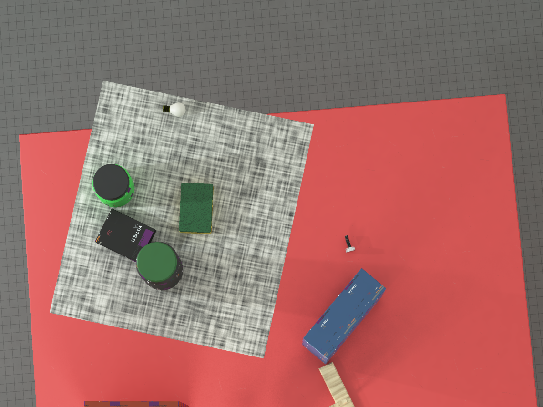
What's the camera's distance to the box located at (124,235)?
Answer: Roughly 3.51 meters.
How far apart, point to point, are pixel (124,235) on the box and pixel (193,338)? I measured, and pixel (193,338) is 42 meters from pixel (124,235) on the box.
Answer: 42 meters can't be right. It looks like about 0.24 meters.
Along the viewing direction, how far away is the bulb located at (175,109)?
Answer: Roughly 3.54 meters.
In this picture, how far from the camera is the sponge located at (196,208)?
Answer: Roughly 3.52 meters.
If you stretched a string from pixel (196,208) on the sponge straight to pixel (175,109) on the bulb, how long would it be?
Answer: Roughly 0.2 meters.
